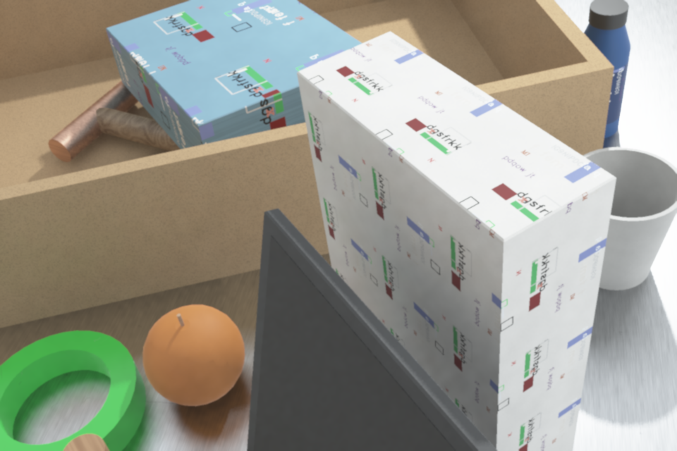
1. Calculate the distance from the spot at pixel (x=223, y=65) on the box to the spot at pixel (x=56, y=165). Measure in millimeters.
207 mm
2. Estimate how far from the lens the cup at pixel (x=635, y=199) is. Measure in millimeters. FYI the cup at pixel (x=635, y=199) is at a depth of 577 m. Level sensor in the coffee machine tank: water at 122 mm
About 577 mm, going by the photo. Is 577 m a typo?
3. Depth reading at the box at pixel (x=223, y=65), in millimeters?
681 mm
